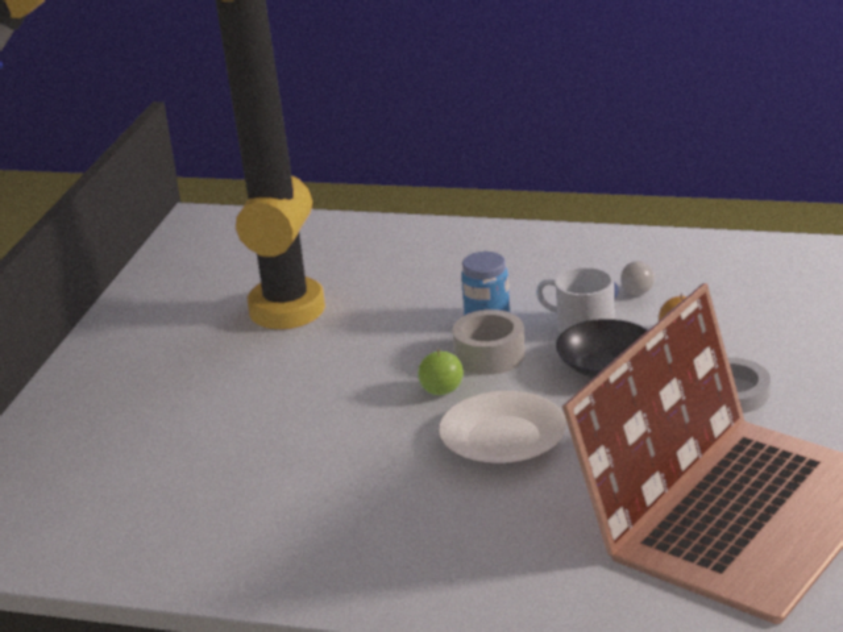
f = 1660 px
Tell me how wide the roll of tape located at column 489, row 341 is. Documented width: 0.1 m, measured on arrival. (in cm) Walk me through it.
Real size = 10.0 cm (from the question)
No estimate is needed, so the answer is 10.0 cm.
